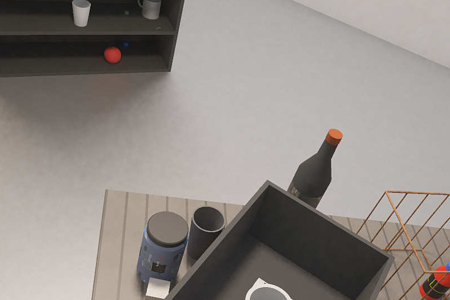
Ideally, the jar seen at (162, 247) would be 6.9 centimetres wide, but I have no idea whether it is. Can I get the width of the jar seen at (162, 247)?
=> Just about 8.1 centimetres.
